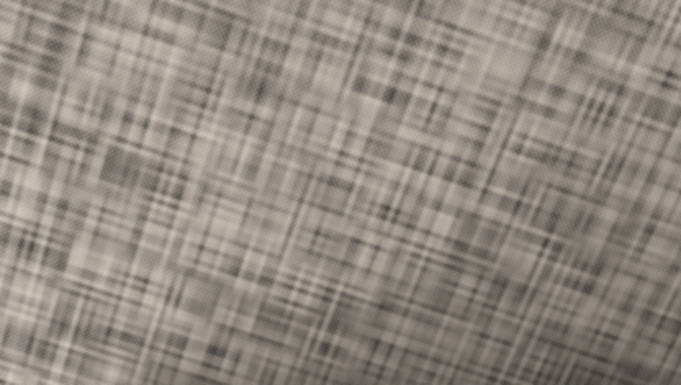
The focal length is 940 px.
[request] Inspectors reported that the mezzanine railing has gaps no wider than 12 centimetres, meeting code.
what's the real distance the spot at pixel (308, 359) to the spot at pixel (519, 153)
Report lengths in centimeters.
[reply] 4 cm
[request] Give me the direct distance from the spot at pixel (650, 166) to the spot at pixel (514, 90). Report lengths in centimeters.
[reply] 2.1 cm
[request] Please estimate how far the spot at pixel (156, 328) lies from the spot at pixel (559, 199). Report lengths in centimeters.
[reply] 5.7 cm
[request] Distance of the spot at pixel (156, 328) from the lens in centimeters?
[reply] 12.8 cm
